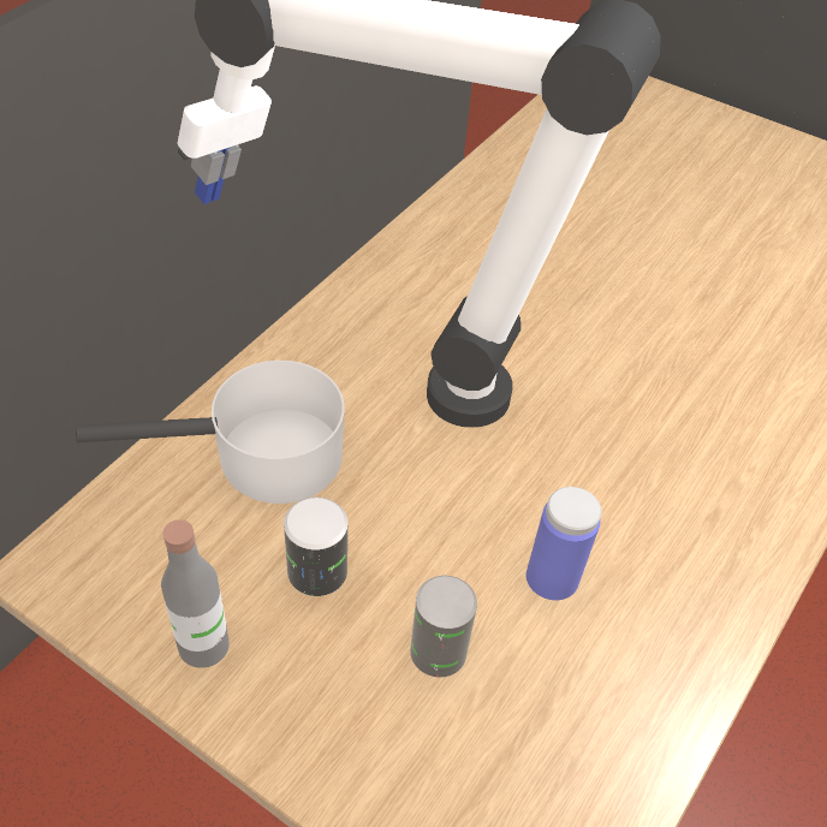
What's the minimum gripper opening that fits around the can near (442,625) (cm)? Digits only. 6.2
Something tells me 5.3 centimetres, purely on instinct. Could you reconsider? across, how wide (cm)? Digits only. 6.2
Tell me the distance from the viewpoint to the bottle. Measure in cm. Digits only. 103
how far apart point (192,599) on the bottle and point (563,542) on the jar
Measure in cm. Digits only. 41.2
